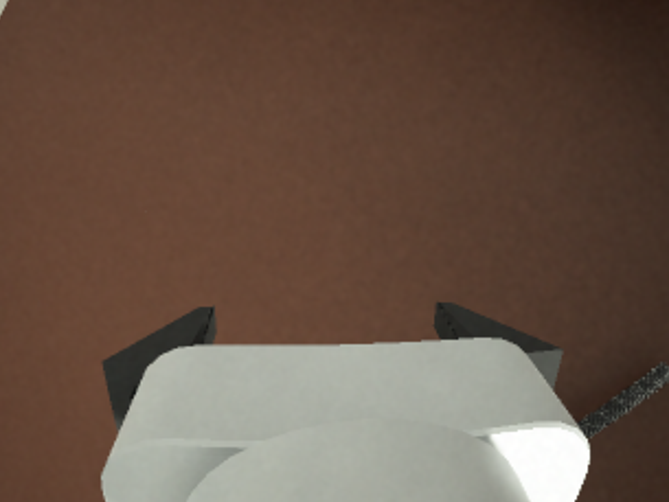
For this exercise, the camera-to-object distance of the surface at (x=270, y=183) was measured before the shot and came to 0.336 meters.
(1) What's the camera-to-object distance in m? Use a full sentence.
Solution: The camera sees the surface at (x=270, y=183) at a depth of 0.336 meters.
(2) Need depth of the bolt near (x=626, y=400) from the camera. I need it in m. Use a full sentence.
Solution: The distance from the camera to the bolt near (x=626, y=400) is 0.278 meters.
